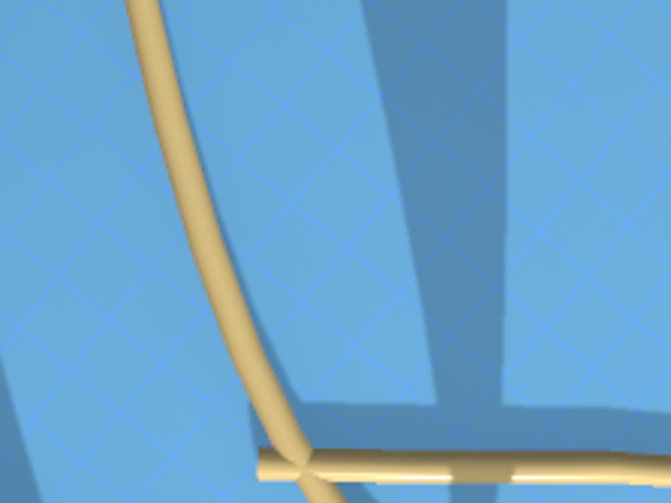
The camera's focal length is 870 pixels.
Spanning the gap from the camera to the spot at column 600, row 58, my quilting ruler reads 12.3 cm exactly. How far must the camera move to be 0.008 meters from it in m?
0.115 meters
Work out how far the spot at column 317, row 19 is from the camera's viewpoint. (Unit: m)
Approx. 0.122 meters
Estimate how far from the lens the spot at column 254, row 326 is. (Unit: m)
Approx. 0.12 meters
